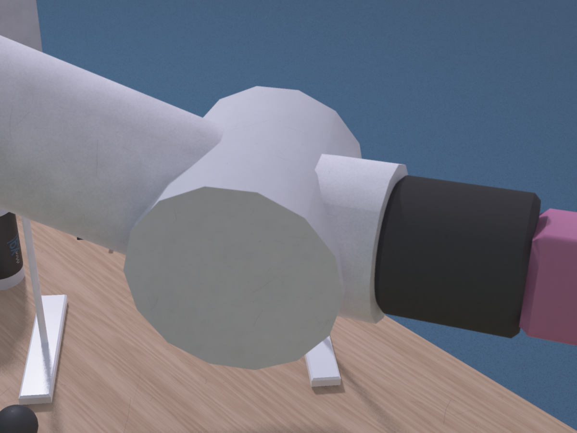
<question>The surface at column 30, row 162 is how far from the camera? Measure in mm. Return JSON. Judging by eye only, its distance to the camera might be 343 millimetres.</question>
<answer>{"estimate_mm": 359}</answer>
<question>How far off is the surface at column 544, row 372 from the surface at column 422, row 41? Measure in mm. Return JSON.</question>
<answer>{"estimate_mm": 2058}</answer>
